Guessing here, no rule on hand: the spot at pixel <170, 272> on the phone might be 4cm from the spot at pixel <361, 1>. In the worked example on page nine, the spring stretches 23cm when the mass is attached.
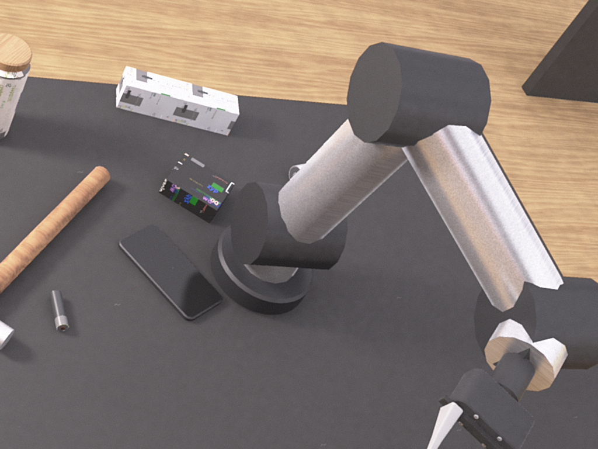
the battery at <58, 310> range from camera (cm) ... 128
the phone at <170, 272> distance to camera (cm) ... 140
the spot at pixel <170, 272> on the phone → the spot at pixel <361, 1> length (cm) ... 210
